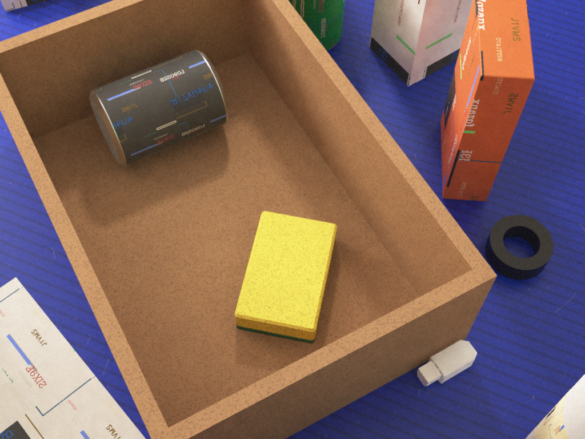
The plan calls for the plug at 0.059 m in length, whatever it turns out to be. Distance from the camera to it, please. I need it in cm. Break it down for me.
Real size ≈ 5.1 cm
Opposite edges: (420, 379), (473, 348)
Apparent size = √((473 − 420)² + (379 − 348)²) = 61 px
Focal length ≈ 800 px
Distance = focal length × real size ÷ apparent size = 800 × 5.1 ÷ 61 = 66.9 cm
